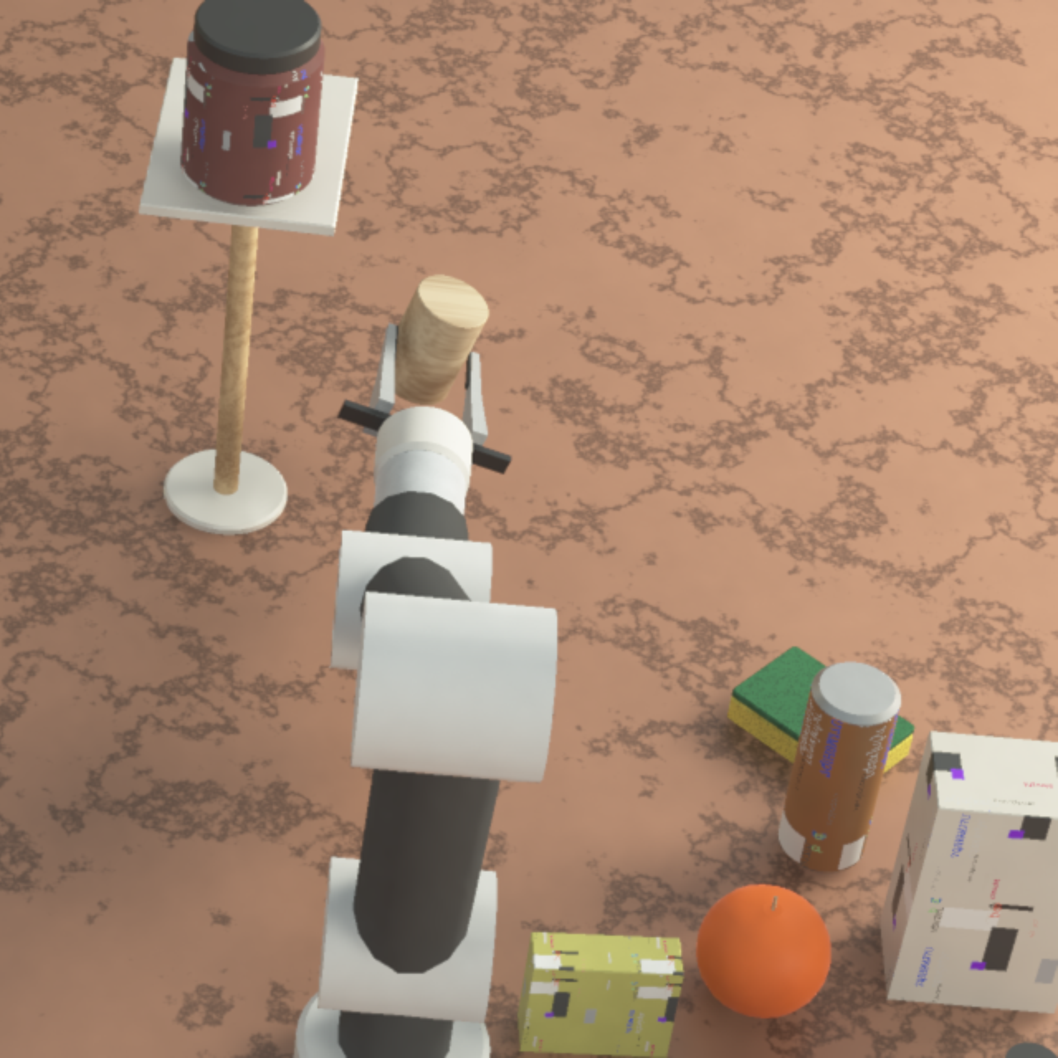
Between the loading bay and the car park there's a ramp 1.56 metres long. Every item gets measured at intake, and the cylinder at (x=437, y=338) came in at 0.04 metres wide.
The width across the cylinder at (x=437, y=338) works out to 0.04 metres.
